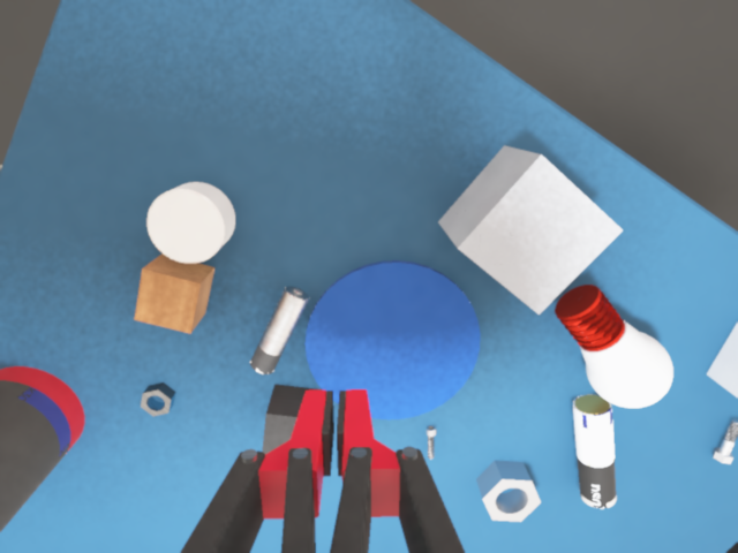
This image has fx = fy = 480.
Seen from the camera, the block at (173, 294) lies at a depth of 231 mm.
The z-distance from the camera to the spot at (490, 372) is 284 mm.
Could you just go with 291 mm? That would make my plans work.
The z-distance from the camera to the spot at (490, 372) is 284 mm.
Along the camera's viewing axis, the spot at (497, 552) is 332 mm out.
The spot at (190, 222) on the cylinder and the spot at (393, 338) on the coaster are 123 mm apart.
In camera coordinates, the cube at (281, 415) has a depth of 255 mm.
